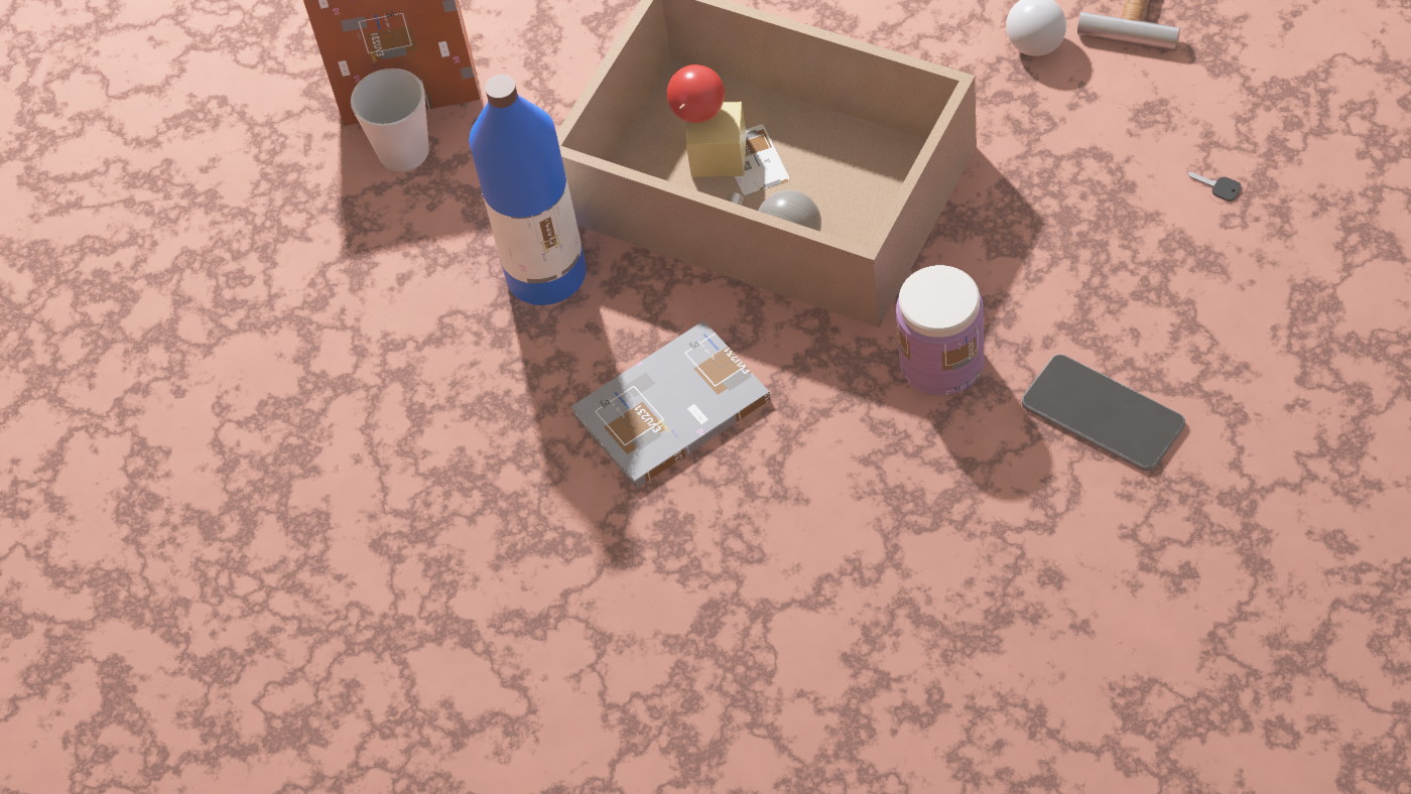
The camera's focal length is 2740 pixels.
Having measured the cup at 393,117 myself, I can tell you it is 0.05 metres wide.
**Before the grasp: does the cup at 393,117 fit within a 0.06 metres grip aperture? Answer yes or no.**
Yes

